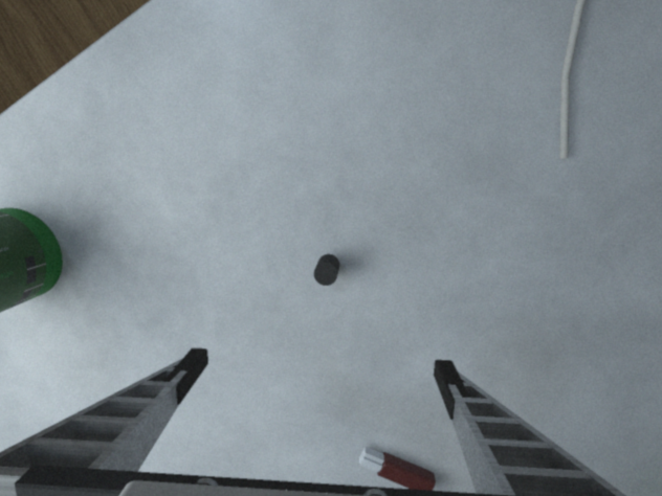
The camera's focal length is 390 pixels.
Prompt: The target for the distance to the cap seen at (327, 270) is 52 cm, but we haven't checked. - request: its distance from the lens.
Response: About 23.9 cm.

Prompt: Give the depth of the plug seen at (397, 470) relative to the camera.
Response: About 27.9 cm.

